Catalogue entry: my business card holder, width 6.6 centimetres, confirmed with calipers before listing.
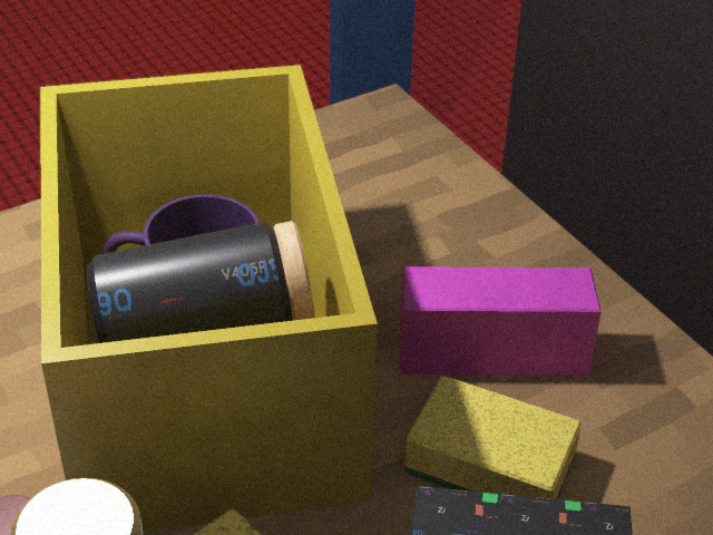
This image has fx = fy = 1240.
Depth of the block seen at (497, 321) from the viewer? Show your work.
Real size ≈ 8.2 cm
Edge pixels: (499, 373), (500, 267)
Size in the image = √((500 − 499)² + (373 − 267)²) = 106 px
Depth = focal length × real size ÷ size in the image = 1240 × 8.2 ÷ 106 = 95.9 cm
